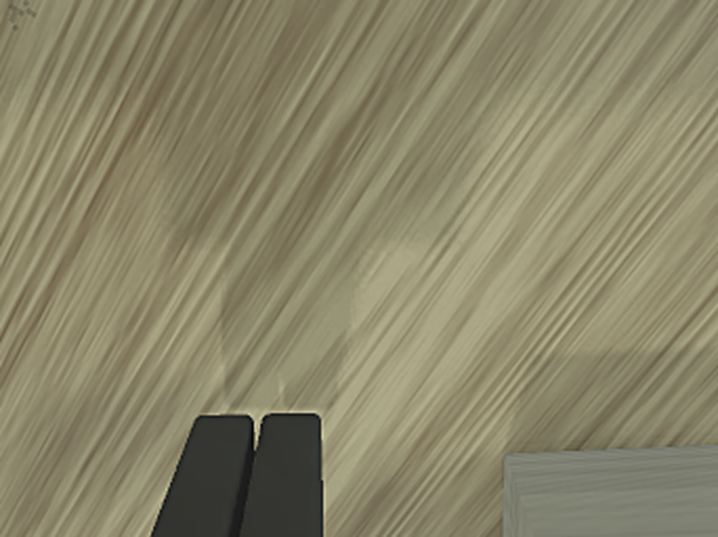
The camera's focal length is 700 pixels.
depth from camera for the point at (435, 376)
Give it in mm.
108
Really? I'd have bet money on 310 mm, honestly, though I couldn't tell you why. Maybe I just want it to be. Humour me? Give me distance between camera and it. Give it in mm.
108
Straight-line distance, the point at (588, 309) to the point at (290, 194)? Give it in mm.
47
